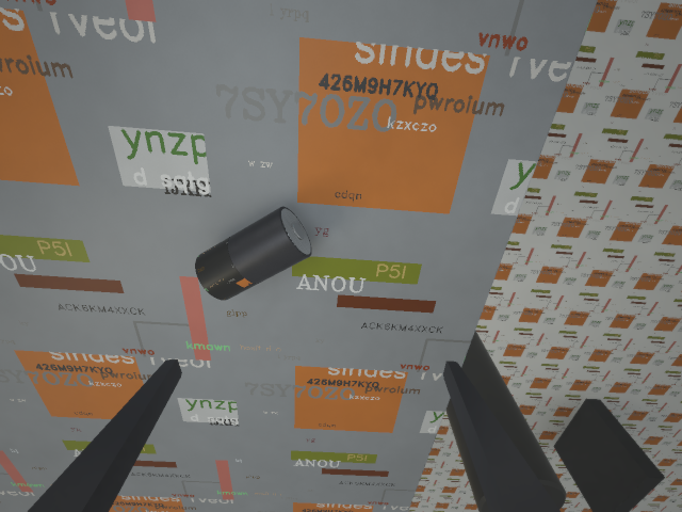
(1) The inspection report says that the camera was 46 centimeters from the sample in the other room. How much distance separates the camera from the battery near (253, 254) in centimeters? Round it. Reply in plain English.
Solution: Relative to the camera, the battery near (253, 254) sits at a depth of 17 centimeters.
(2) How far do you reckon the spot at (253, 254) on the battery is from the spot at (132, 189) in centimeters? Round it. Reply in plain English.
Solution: Taking depth into account, the spot at (253, 254) on the battery and the spot at (132, 189) are 9 centimeters apart.
